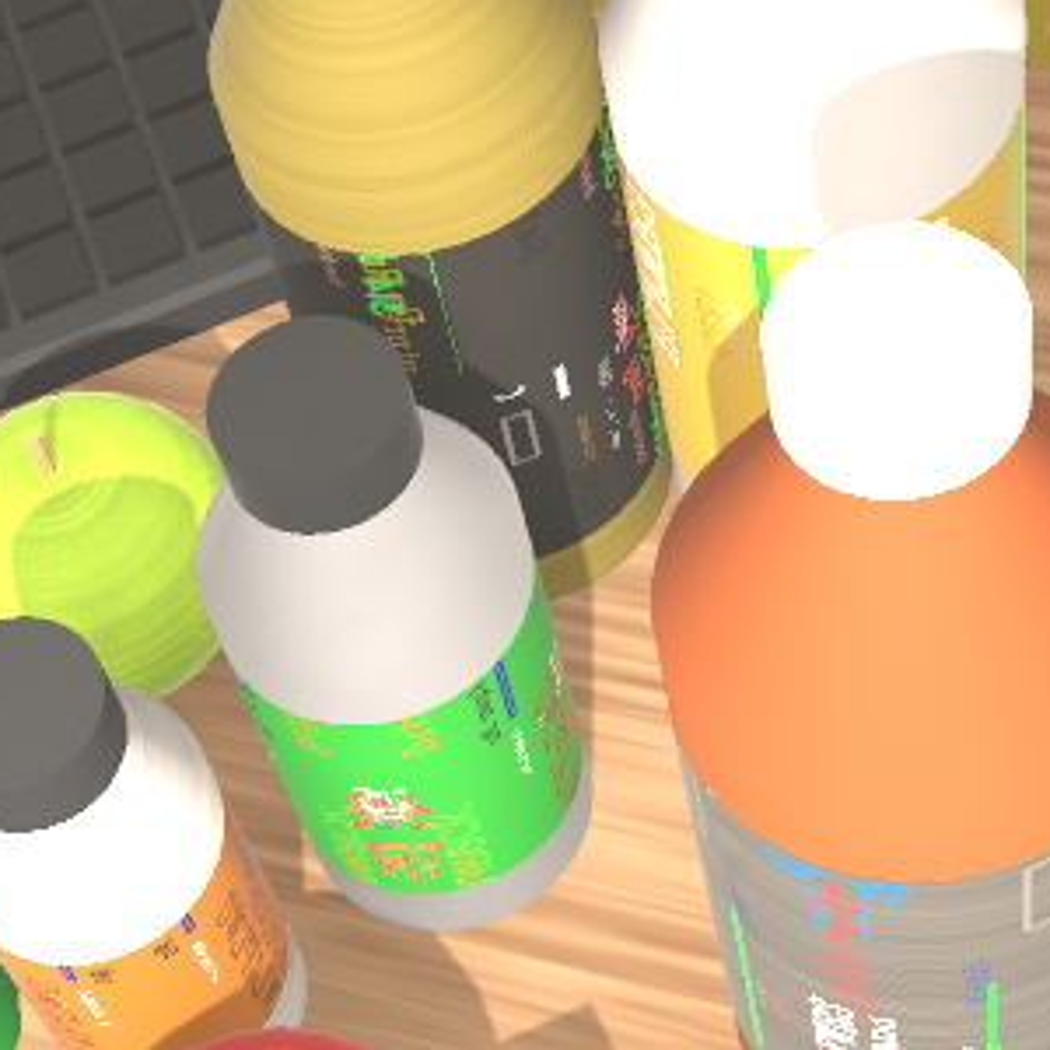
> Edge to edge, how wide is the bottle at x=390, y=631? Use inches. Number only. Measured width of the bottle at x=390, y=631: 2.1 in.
2.1
